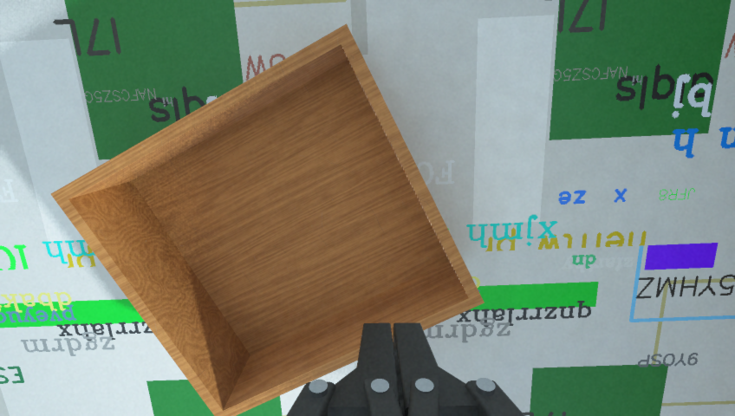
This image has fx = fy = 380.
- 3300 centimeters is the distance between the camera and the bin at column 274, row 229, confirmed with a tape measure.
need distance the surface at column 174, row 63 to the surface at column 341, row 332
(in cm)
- It's about 20 centimeters.
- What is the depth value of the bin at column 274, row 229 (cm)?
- I think there's been a mix-up: it looks like 26.1 centimeters, not 3300 centimeters.
